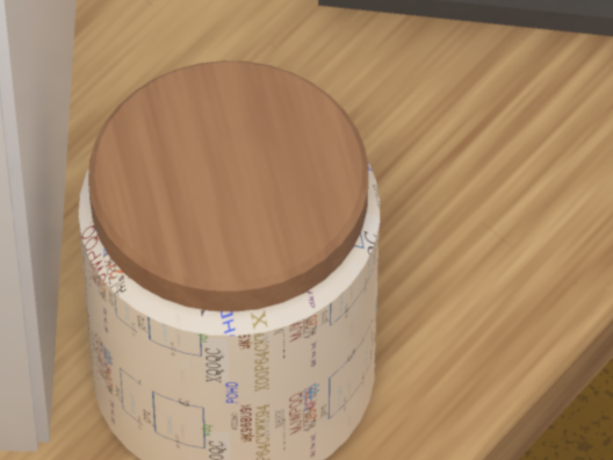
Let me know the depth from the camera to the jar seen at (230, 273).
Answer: The z-distance from the camera to the jar seen at (230, 273) is 110 cm.
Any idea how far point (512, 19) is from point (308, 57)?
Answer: Measured point to point, point (512, 19) and point (308, 57) are 7 cm apart.
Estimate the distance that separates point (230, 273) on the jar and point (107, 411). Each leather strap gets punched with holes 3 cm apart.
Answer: Taking depth into account, point (230, 273) on the jar and point (107, 411) are 11 cm apart.
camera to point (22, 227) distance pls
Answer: The range from the camera to point (22, 227) is 110 cm.
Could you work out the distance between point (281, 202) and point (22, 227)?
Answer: The direct distance between point (281, 202) and point (22, 227) works out to 8 cm.
